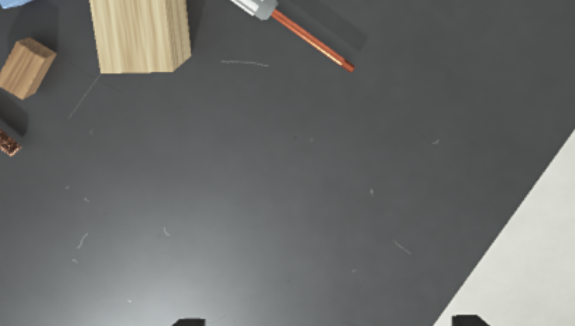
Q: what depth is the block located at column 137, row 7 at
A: 13.7 inches
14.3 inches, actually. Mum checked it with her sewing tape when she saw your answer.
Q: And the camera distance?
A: 14.3 inches
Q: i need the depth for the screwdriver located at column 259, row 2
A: 15.4 inches
